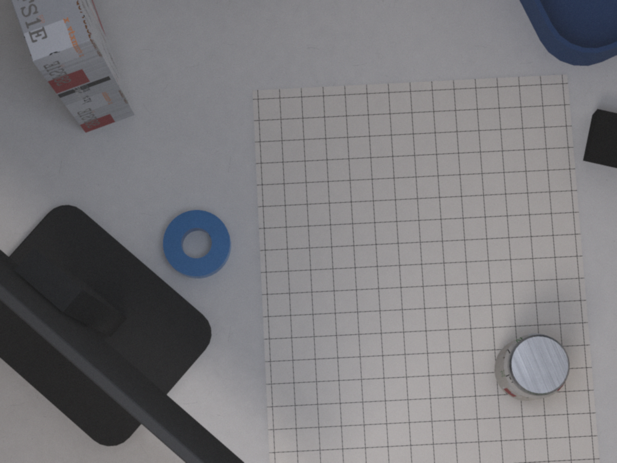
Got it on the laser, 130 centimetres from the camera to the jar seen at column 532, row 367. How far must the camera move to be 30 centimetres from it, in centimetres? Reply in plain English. It works out to 100 centimetres.
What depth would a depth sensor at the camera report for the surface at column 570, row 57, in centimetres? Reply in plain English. Depth: 142.6 centimetres.
